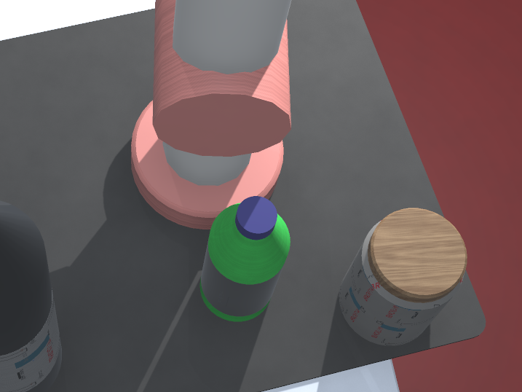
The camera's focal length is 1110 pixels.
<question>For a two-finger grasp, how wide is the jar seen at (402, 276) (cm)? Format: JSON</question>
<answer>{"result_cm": 7.8}</answer>
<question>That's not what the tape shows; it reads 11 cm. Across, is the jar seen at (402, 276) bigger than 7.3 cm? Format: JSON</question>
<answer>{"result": true}</answer>
